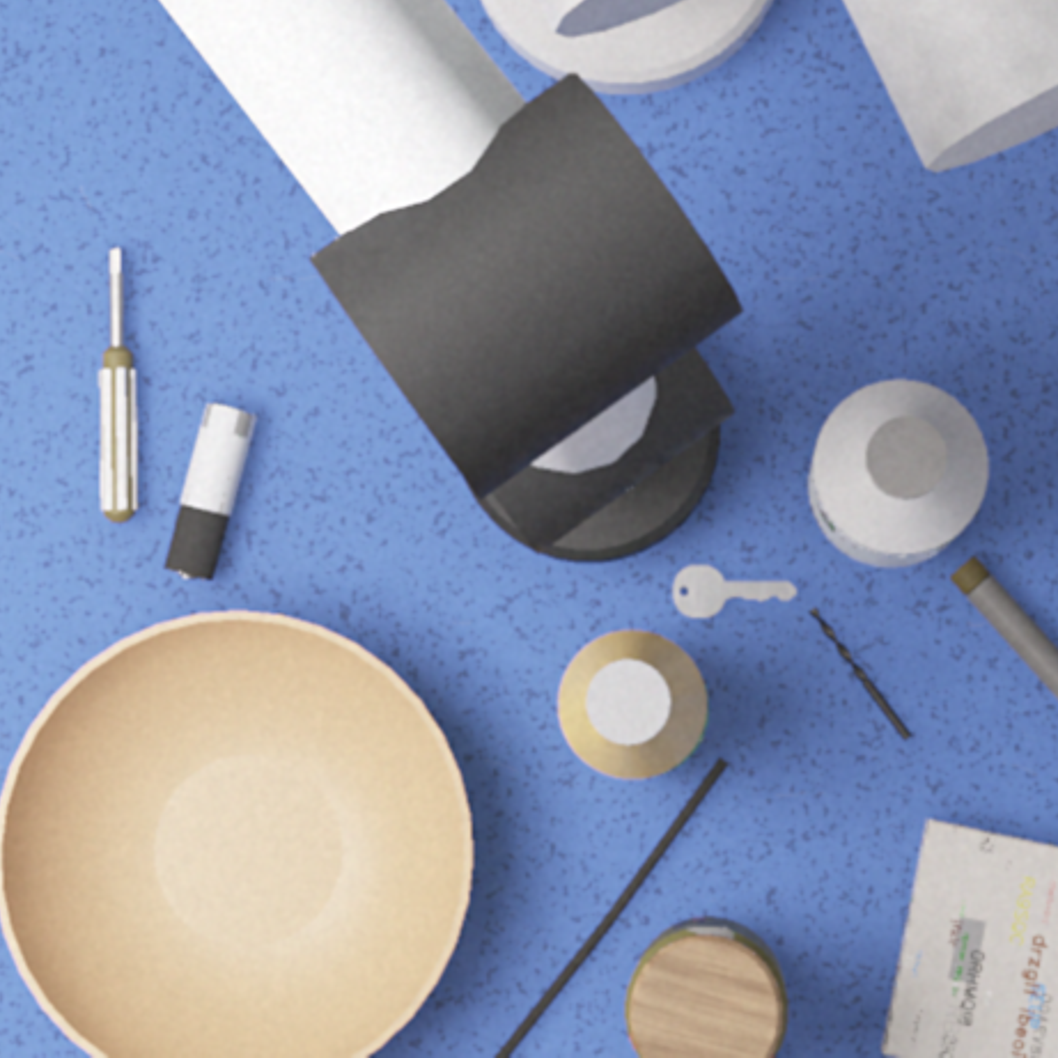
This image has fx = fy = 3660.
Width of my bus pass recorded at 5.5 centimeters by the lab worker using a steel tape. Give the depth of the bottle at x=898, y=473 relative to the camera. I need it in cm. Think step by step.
Actual size: about 7.1 cm
Opposite edges: (830, 538), (961, 407)
Apparent size = sqrt((961 - 830)^2 + (538 - 407)^2) = 185 px
Distance from the camera = focal length * actual size / apparent size = 3660 * 7.1 / 185 = 140.5 cm
